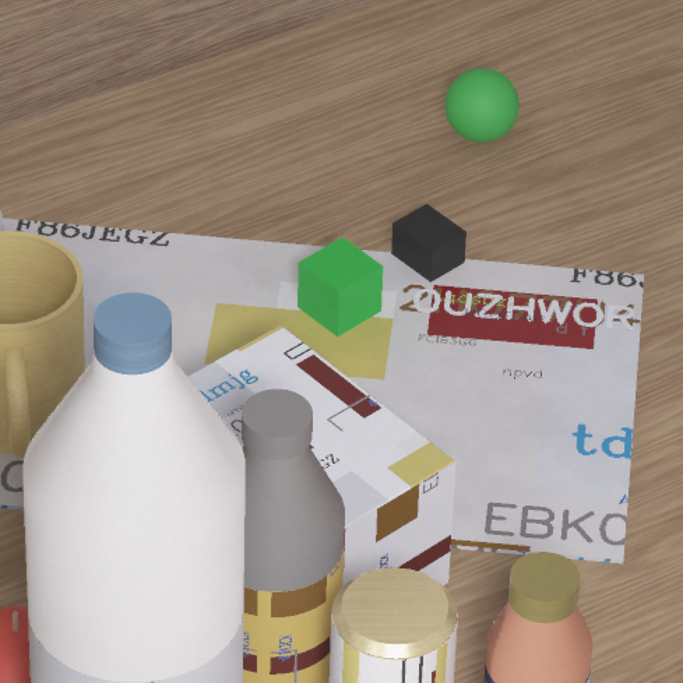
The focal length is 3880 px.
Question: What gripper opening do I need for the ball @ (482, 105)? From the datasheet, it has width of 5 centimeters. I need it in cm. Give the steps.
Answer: True span = 5.0 cm, as given
No estimate is needed, so the answer is 5.0 cm.
